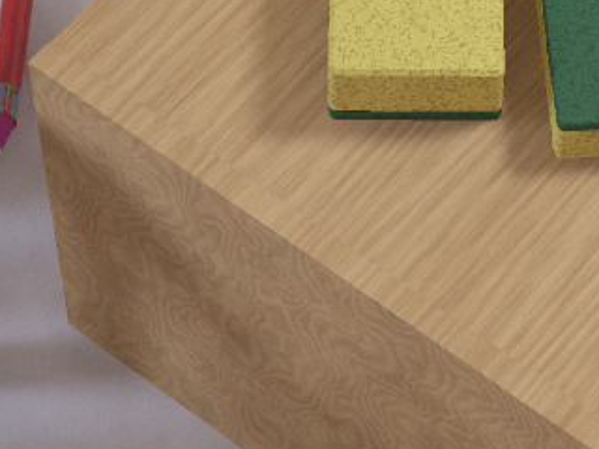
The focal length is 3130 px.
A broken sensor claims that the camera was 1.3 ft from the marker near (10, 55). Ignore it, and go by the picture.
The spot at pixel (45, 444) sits 5 ft from the camera.
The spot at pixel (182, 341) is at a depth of 4.8 ft.
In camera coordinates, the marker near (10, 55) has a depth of 5.3 ft.
